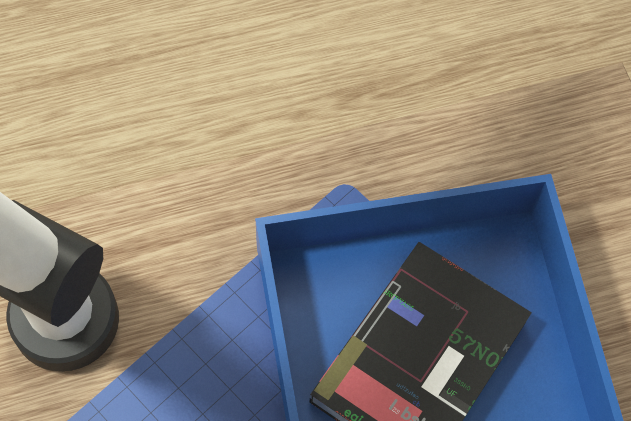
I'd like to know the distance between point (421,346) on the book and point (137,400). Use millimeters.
282 mm
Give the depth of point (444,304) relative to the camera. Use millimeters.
1126 mm
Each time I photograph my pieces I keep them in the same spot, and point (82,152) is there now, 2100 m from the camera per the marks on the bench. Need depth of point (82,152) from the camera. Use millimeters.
2100 m can't be right. It looks like about 2112 mm.
